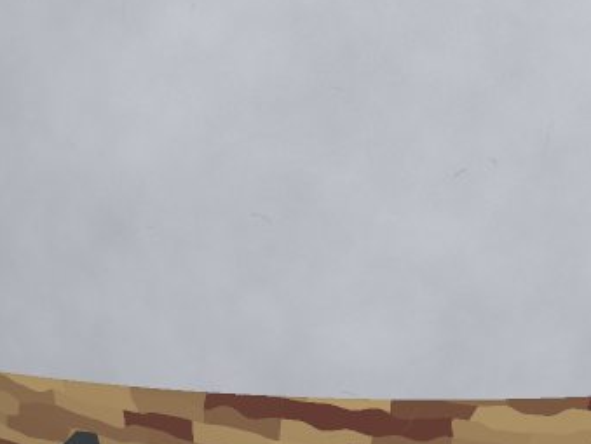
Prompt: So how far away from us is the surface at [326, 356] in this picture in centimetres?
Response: 22.5 cm

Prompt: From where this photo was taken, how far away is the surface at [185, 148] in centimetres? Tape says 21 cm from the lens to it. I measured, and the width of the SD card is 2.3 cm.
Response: 21 cm

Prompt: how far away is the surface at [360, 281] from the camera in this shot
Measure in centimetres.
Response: 21.6 cm

